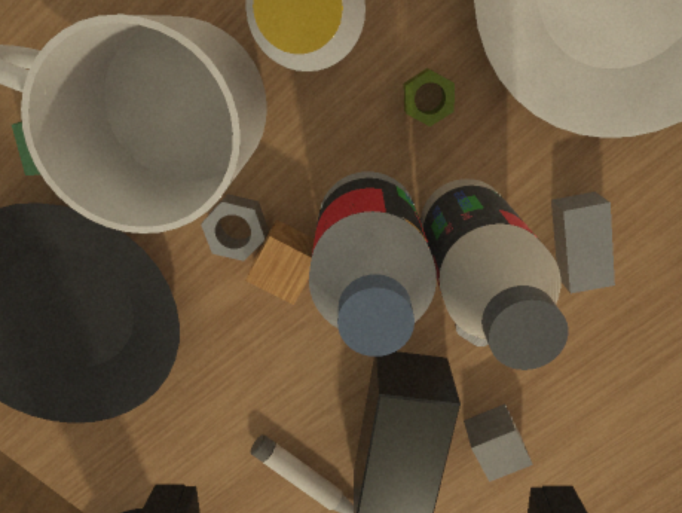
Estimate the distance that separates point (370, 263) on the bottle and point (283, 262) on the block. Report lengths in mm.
Close to 98 mm.
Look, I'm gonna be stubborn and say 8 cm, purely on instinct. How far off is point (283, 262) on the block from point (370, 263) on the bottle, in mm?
They're about 98 mm apart.
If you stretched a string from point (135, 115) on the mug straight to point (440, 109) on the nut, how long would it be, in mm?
Close to 167 mm.
